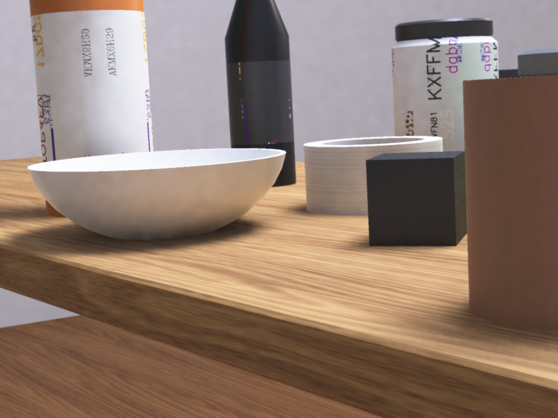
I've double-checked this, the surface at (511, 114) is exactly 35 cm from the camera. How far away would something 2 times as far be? 70 cm
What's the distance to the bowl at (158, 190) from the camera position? 57.7 cm
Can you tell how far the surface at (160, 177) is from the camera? 57.4 cm
